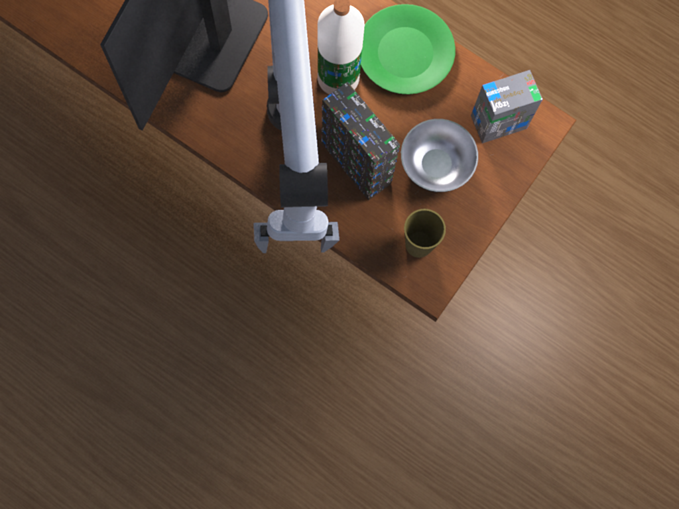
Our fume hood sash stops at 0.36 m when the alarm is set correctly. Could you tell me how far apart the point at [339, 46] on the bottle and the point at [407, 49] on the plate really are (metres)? Measured in 3D, the distance from the point at [339, 46] on the bottle to the point at [407, 49] on the plate is 0.29 m.
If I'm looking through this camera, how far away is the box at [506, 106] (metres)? The camera is separated from the box at [506, 106] by 1.94 m.
